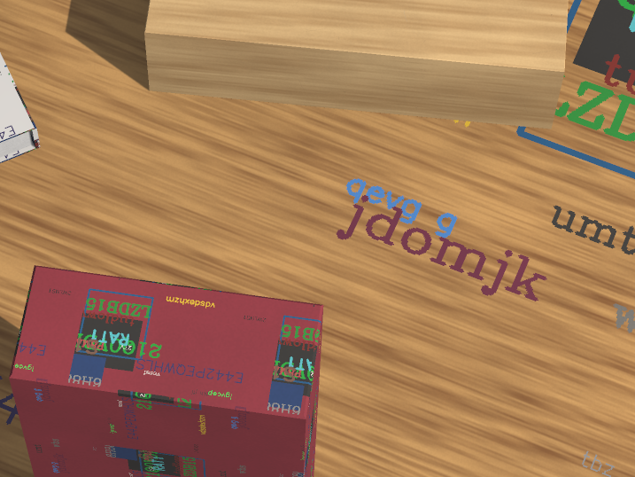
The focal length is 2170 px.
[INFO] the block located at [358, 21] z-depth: 0.862 metres.
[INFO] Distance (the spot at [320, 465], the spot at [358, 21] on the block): 0.177 metres.
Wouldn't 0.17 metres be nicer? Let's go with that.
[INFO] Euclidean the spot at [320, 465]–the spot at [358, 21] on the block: 0.177 metres.
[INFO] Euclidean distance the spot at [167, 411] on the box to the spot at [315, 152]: 0.264 metres.
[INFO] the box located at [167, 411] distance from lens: 0.641 metres.
